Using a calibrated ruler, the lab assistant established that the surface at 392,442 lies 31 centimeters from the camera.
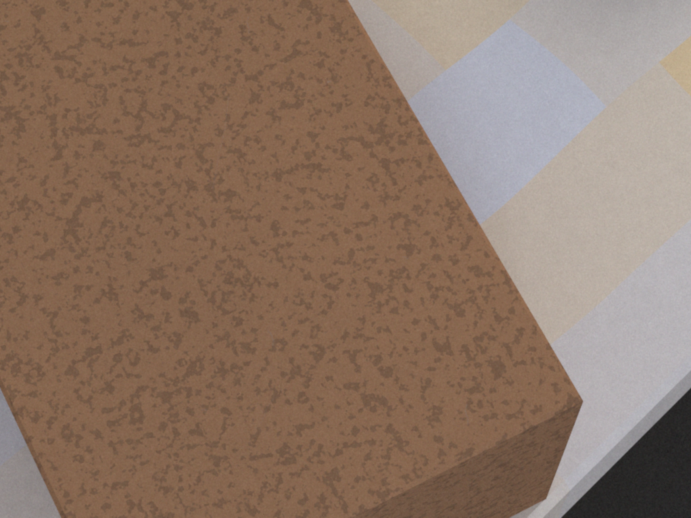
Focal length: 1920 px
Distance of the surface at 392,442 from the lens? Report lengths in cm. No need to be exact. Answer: 31 centimeters
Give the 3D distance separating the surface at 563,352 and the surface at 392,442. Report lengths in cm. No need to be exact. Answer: approx. 8 centimeters
